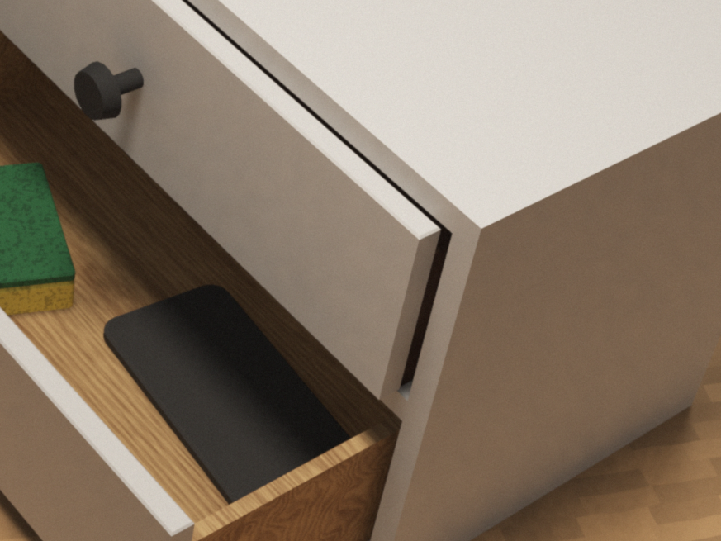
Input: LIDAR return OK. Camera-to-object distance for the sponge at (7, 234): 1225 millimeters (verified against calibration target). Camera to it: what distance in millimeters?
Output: 1225 millimeters
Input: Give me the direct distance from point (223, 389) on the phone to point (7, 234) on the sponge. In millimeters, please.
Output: 179 millimeters
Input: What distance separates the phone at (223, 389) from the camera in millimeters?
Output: 1189 millimeters
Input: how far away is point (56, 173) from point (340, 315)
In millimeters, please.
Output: 380 millimeters
